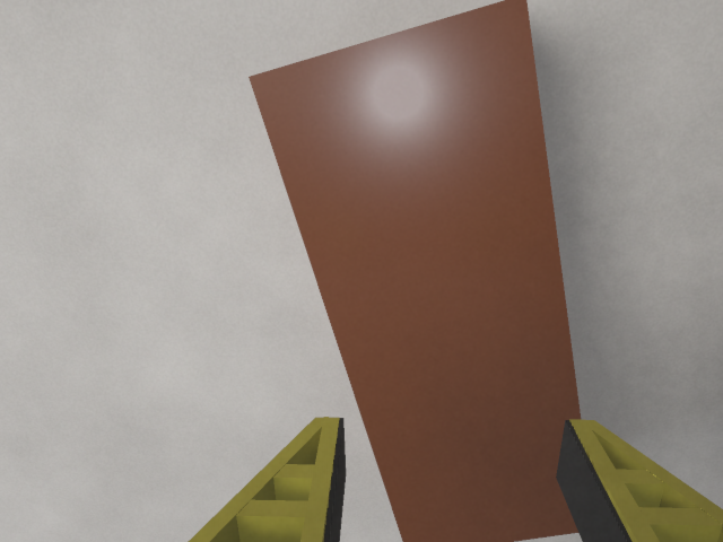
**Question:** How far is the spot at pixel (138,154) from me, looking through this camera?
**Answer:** Roughly 135mm

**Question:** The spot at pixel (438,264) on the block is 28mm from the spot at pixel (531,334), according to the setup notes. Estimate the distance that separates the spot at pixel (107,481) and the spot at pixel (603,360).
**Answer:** Roughly 172mm

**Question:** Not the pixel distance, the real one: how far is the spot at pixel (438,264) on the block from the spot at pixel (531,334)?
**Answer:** 28mm

